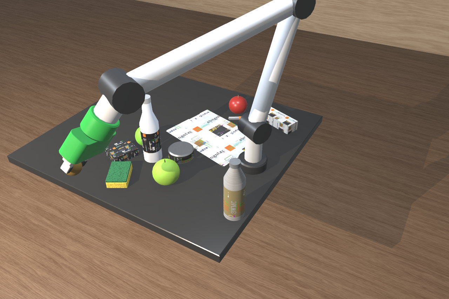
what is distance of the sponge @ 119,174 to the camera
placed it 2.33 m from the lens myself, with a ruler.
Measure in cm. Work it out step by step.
Distance from the camera = 233.0 cm, as given
There's nothing to calculate: the depth is 233.0 cm.
